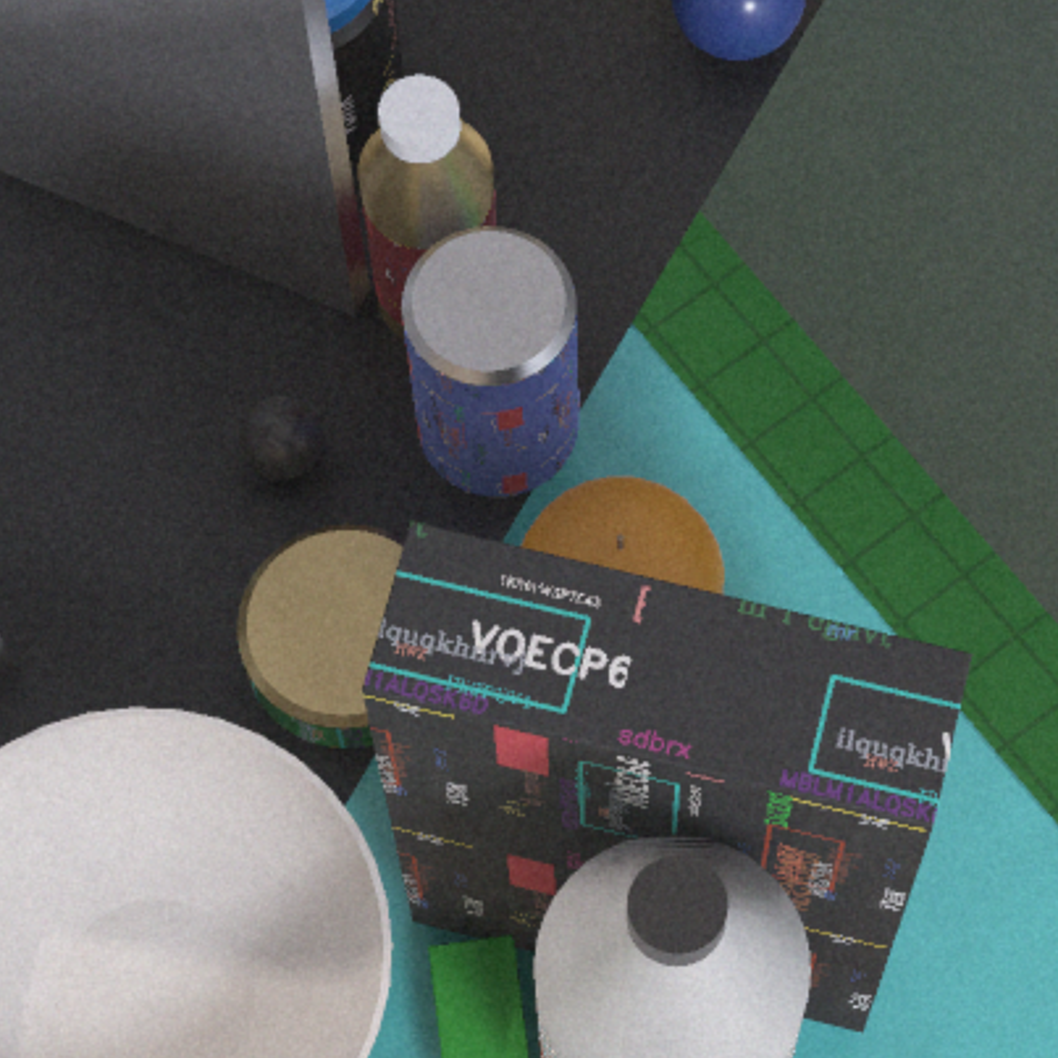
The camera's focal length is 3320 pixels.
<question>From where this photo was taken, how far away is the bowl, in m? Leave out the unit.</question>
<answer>1.29</answer>
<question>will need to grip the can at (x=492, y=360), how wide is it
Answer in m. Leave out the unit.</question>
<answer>0.06</answer>
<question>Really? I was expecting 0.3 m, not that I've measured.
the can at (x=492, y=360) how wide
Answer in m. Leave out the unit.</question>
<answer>0.06</answer>
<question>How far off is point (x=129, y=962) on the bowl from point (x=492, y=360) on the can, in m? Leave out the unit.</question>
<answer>0.27</answer>
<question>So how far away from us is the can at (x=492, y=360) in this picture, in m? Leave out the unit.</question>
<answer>1.24</answer>
